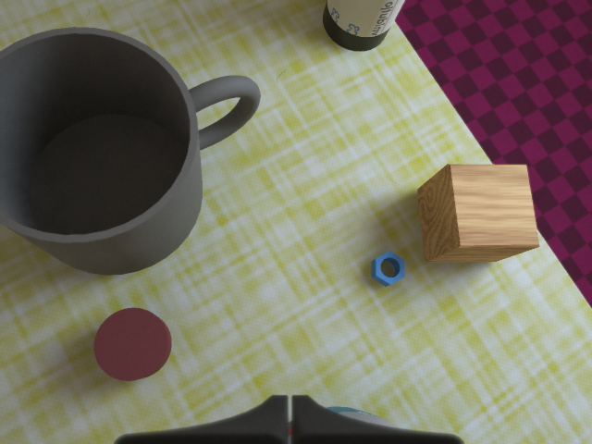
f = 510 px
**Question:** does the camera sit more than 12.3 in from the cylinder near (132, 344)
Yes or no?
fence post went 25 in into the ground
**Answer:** No.

